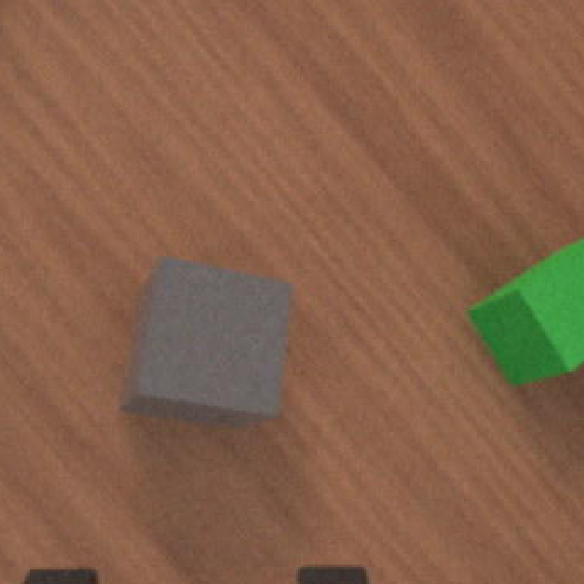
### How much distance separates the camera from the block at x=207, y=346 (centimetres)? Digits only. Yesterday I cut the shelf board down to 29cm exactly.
19.6

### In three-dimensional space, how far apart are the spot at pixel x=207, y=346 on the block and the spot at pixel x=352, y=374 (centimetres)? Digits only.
7.2

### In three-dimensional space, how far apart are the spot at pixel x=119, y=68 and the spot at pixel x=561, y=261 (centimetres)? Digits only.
16.8

